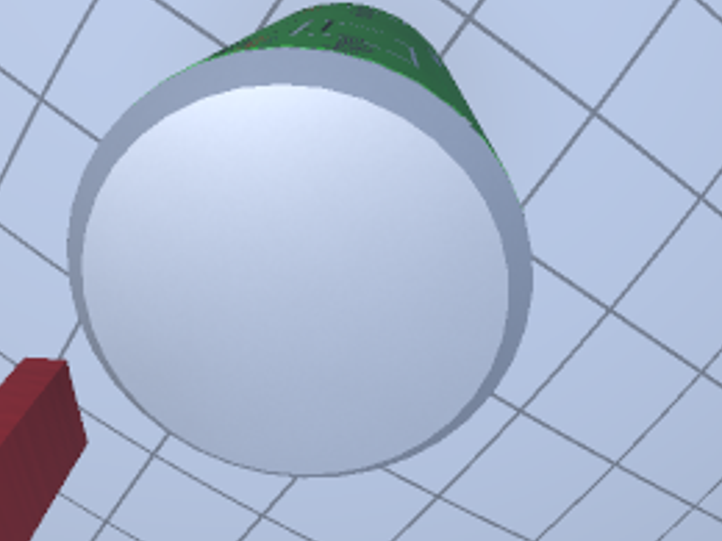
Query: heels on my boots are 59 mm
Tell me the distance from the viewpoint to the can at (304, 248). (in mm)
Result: 94 mm
